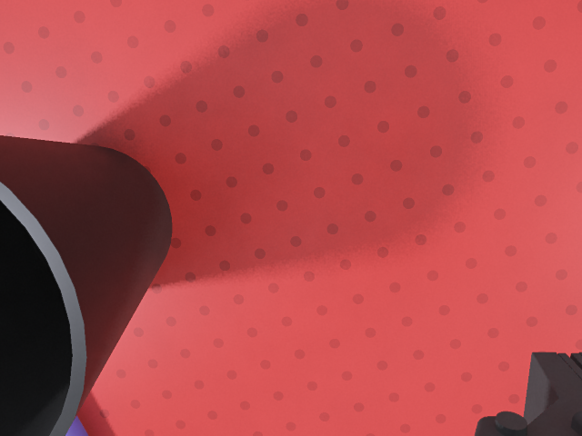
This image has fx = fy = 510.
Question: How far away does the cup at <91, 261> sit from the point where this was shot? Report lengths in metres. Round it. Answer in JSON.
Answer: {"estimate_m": 0.12}

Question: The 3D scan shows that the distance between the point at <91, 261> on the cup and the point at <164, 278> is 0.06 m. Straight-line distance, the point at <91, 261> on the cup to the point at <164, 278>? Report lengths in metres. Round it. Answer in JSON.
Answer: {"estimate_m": 0.06}

